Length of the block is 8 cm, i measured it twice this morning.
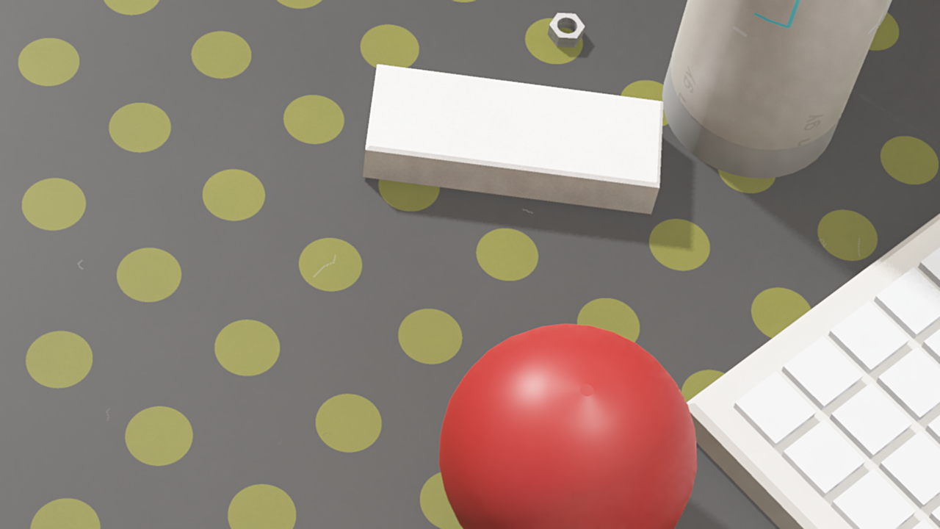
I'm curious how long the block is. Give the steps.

True span = 8.0 cm (as stated)
So the length is 8.0 cm.
